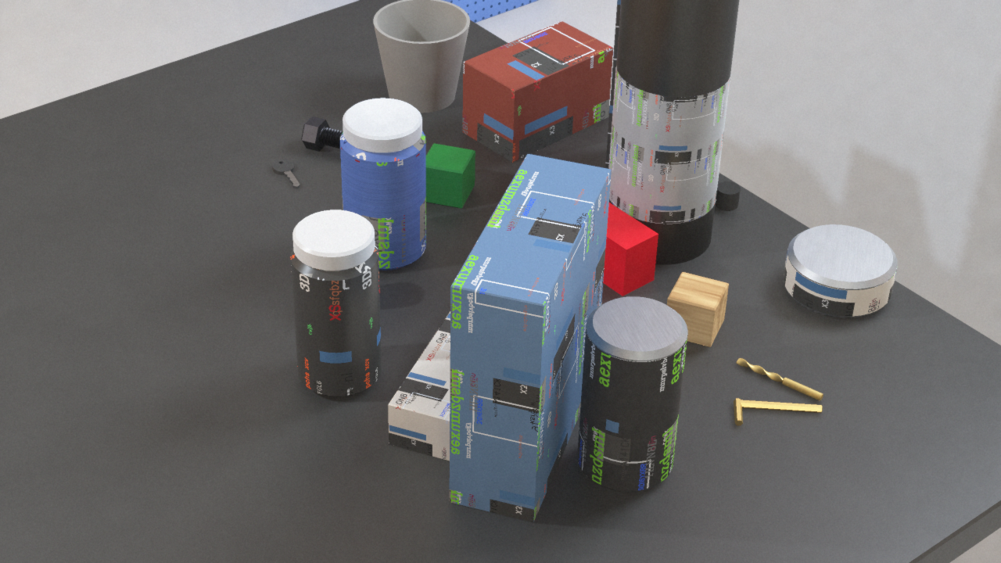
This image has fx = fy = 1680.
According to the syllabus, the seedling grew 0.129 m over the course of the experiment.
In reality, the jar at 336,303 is 0.059 m wide.
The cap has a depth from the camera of 1.403 m.
